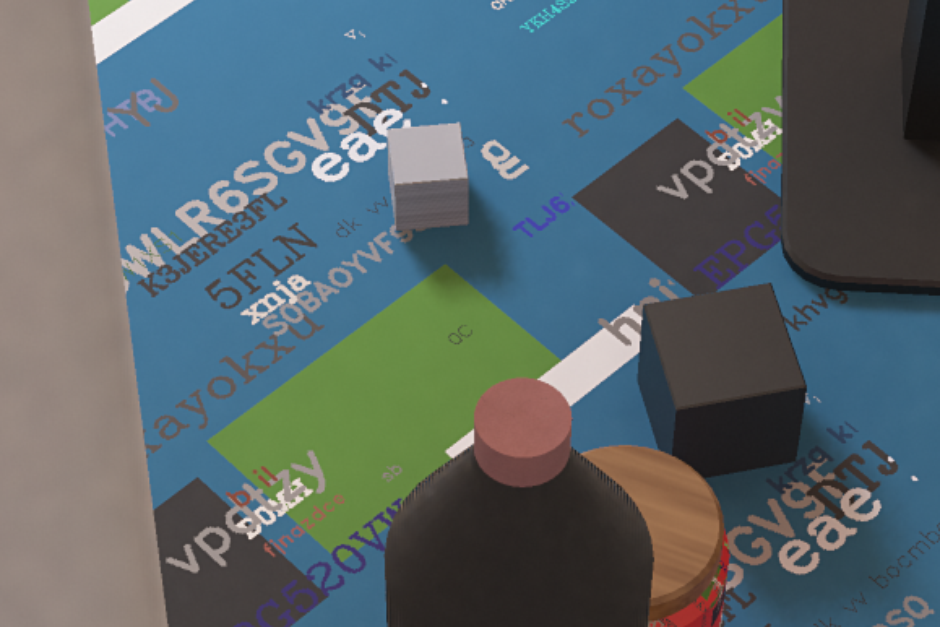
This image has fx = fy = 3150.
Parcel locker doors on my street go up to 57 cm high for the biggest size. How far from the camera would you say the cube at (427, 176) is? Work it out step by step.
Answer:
Real size: about 3.3 cm
Opposite edges: (390, 180), (466, 173)
Size in pixels = sqrt((466 - 390)^2 + (180 - 173)^2) = 76 px
Distance from the camera = focal length * real size / size in pixels = 3150 * 3.3 / 76 = 136.8 cm
